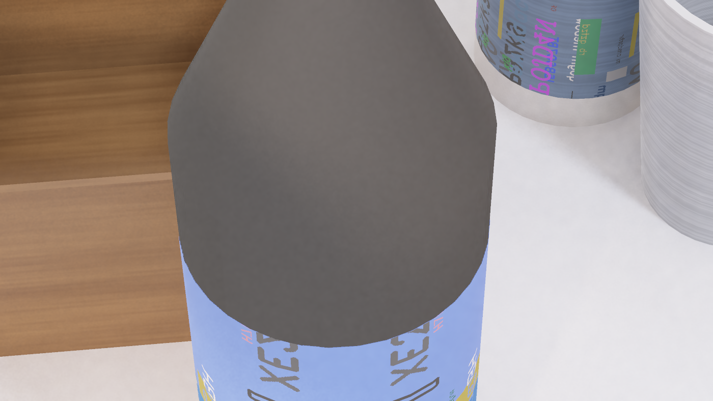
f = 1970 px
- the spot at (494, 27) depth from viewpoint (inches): 27
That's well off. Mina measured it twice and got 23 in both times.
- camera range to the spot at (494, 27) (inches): 23
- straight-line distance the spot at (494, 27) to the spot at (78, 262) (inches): 6
